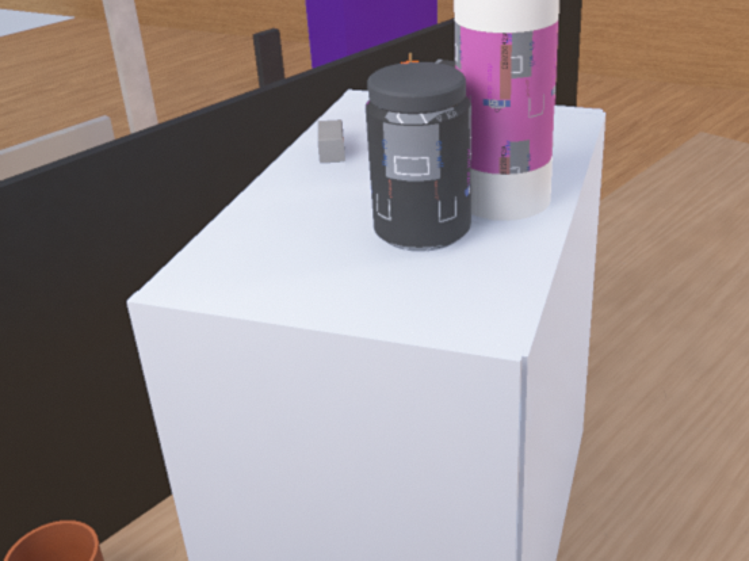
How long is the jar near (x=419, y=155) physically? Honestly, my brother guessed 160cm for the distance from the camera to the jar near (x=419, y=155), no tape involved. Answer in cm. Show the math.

Distance ≈ 64.1 cm
Opposite edges: (415, 62), (421, 250)
Apparent span = √((421 - 415)² + (250 - 62)²) = 188 px
Focal length ≈ 880 px
Physical span = distance × apparent span / focal length = 64.1 × 188 / 880 = 13.7 cm
